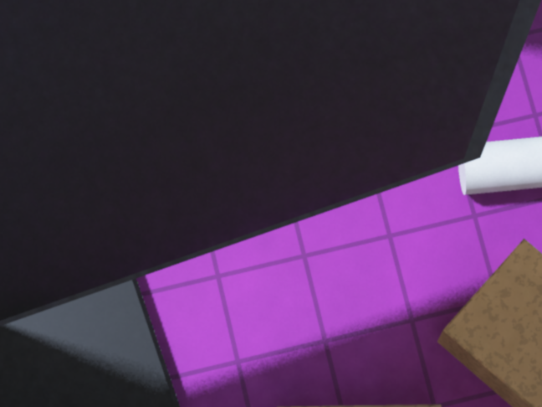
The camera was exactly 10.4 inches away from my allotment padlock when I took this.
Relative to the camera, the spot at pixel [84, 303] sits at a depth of 28.9 inches.
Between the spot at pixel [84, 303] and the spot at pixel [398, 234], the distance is 6.2 inches.
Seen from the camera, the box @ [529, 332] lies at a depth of 27.6 inches.
